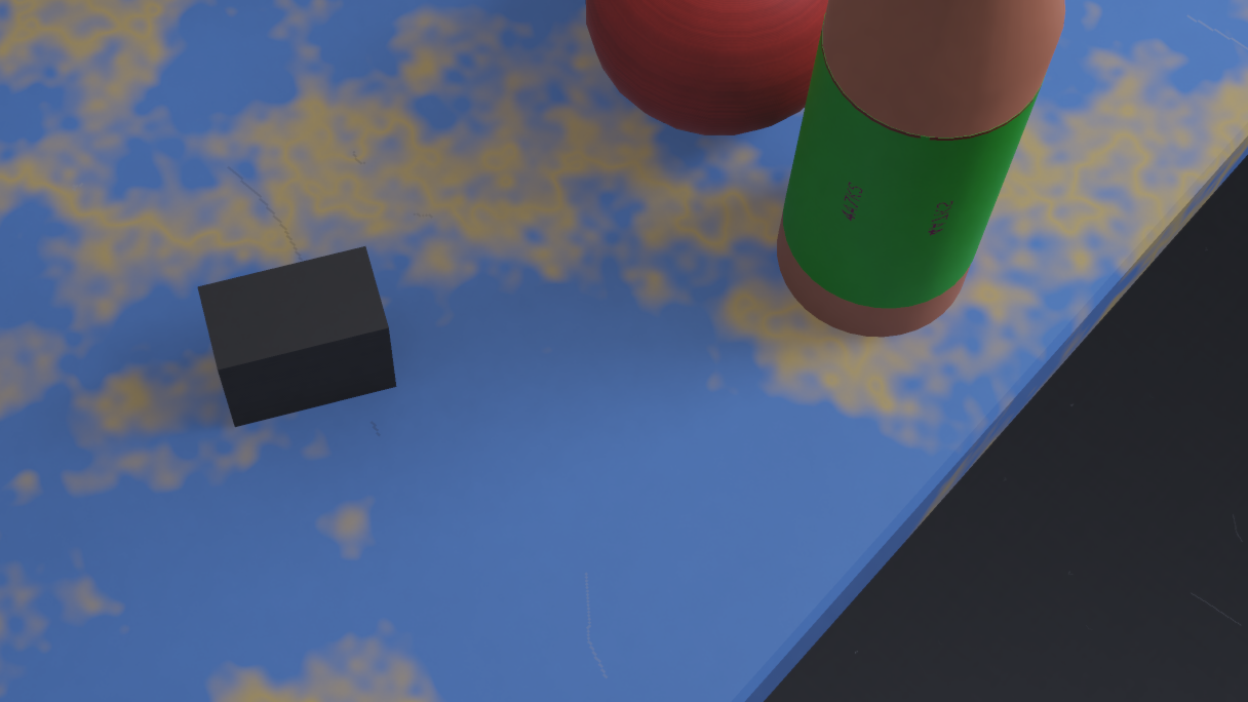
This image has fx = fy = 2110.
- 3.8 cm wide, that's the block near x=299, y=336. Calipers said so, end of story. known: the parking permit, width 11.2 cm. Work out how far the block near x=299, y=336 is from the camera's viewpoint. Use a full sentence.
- The block near x=299, y=336 is at a depth of 46.3 cm.
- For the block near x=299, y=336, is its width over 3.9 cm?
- no
